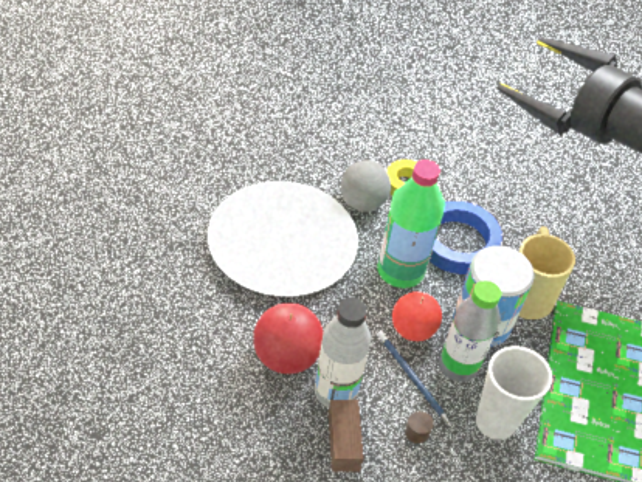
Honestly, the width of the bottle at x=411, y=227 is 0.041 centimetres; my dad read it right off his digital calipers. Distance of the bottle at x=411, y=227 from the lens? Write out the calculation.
0.041 centimetres can't be right, so I'll go by the picture.
True size ≈ 6.1 cm
Edges: (388, 216), (438, 230)
Apparent size = √((438 - 388)² + (230 - 216)²) = 52 px
Focal length ≈ 930 px
Depth = focal length × true size / apparent size = 930 × 6.1 / 52 = 109.1 cm
